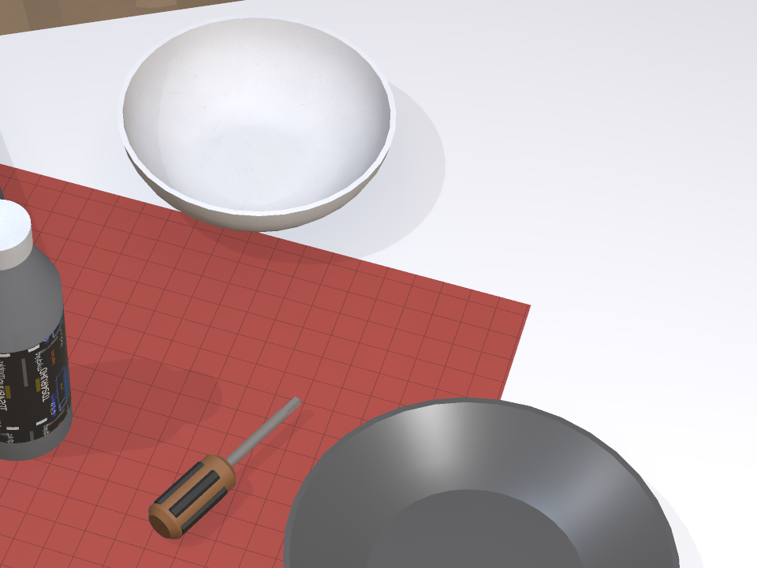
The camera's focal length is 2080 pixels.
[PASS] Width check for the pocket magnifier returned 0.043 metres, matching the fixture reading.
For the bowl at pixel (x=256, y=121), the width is 0.145 metres.
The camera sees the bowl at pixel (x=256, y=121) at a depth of 1.142 metres.
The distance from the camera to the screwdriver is 0.971 metres.
